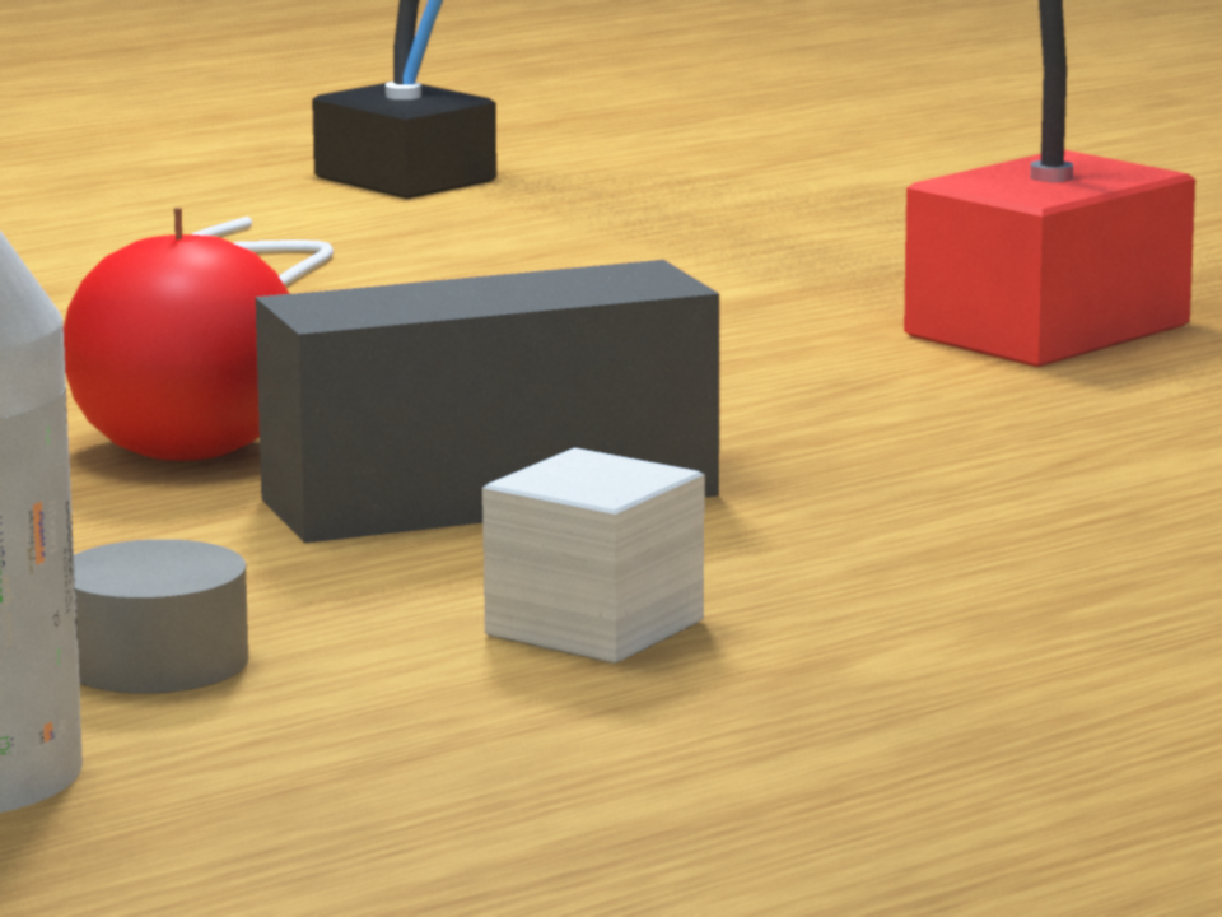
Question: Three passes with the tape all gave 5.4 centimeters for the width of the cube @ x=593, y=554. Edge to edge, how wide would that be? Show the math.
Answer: Actual span = 5.4 cm, as given
So the width is 5.4 cm.
